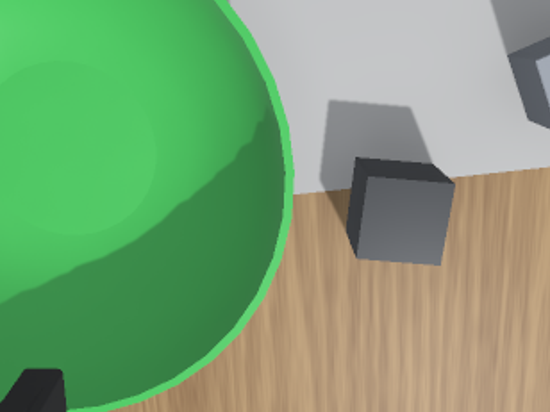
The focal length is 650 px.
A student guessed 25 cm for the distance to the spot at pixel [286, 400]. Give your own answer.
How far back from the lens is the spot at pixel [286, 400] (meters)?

0.307

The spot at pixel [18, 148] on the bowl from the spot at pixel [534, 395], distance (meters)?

0.257

